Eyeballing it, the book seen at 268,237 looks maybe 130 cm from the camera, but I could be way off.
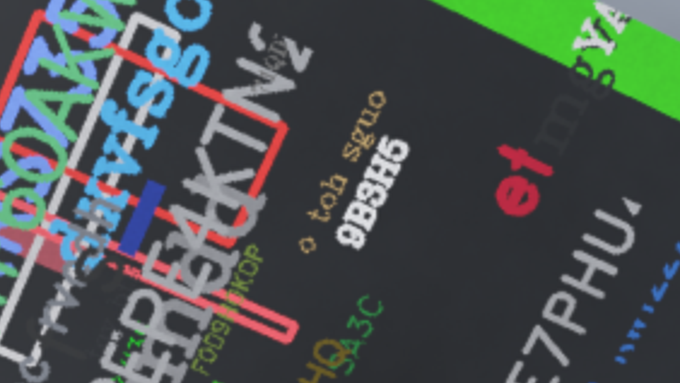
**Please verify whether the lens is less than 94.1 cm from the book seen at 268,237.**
yep

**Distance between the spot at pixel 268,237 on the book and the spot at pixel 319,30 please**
3.2 cm

